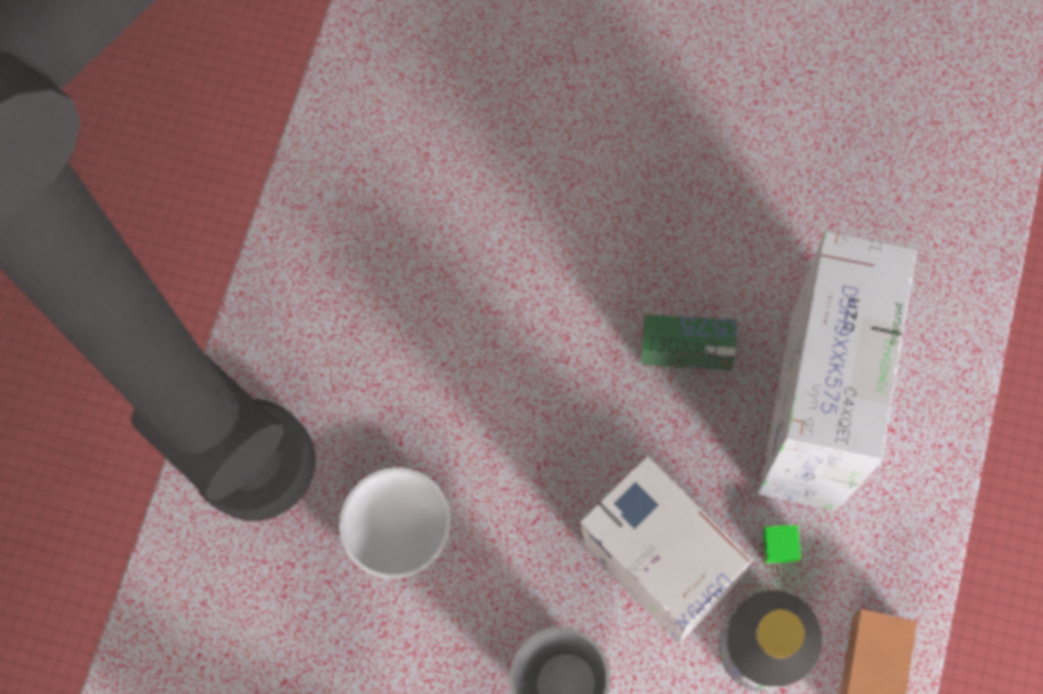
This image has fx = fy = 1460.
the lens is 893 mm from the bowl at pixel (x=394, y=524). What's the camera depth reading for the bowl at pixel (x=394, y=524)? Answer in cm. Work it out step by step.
Distance ~ 89.3 cm (your figure)
There's nothing to calculate: the depth is 89.3 cm.
